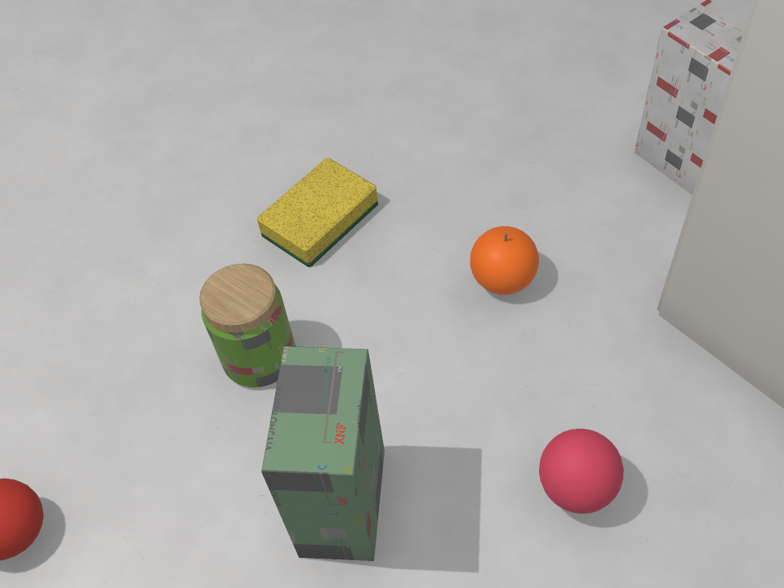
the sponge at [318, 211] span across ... 7.3 cm.
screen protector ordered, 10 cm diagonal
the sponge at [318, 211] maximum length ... 11 cm.
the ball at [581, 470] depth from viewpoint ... 68.2 cm.
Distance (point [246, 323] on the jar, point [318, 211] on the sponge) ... 19.7 cm.
